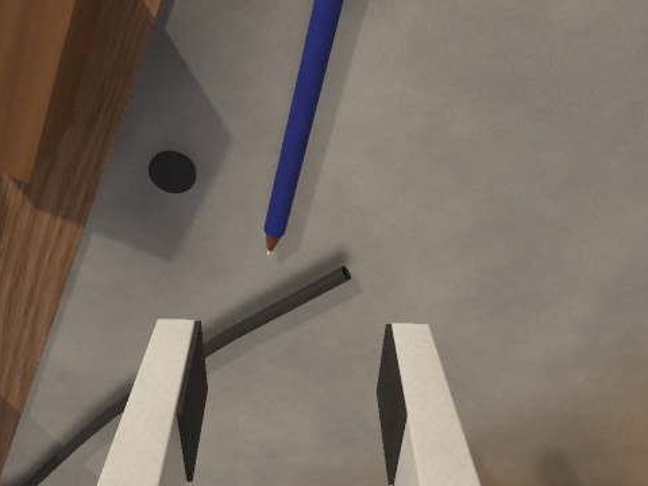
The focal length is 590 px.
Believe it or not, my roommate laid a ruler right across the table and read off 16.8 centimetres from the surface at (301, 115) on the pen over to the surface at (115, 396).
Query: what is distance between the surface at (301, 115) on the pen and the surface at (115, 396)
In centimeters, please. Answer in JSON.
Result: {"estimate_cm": 16.8}
